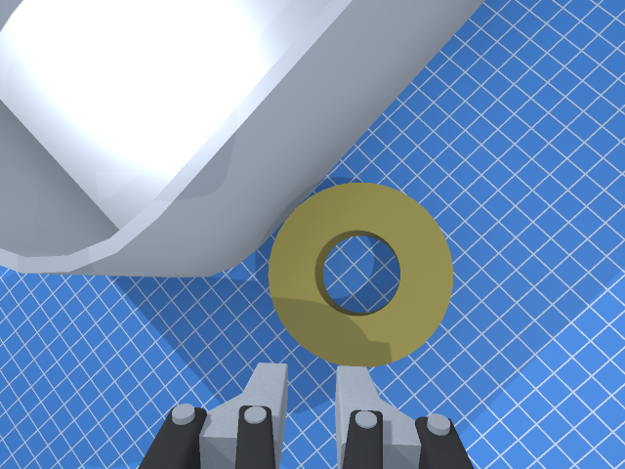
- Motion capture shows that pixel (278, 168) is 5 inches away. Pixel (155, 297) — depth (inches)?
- 7 inches
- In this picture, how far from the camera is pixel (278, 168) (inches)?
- 5 inches
